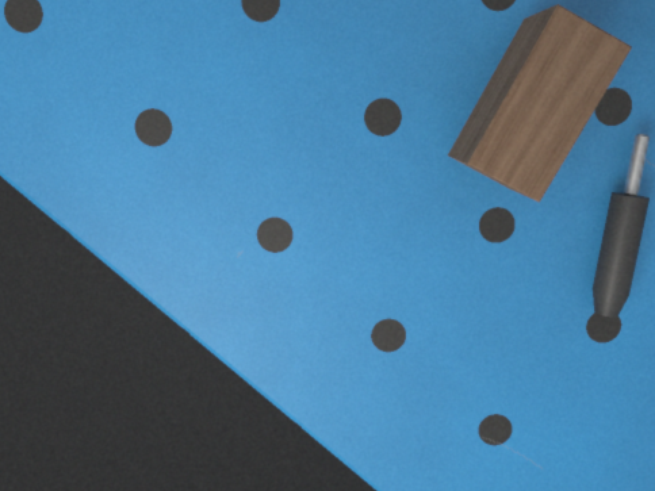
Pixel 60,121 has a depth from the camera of 19.5 centimetres.
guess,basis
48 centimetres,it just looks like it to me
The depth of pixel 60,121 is 19.5 centimetres.
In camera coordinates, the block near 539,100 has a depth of 16.6 centimetres.
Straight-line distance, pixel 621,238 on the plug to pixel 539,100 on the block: 5.5 centimetres.
